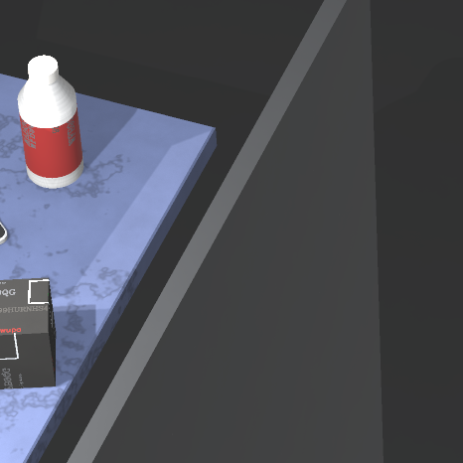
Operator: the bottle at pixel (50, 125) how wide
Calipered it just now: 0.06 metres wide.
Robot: 0.06 metres
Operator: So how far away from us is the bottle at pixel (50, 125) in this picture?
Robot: 3.64 metres
